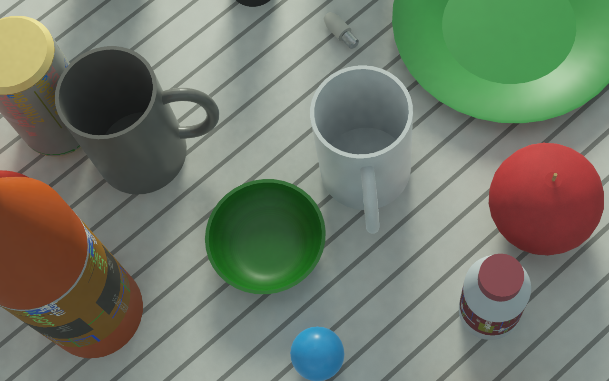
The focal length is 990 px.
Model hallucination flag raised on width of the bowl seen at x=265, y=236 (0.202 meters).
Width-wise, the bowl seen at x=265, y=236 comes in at 0.093 meters.
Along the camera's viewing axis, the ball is 0.709 meters out.
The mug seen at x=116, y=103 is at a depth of 0.809 meters.
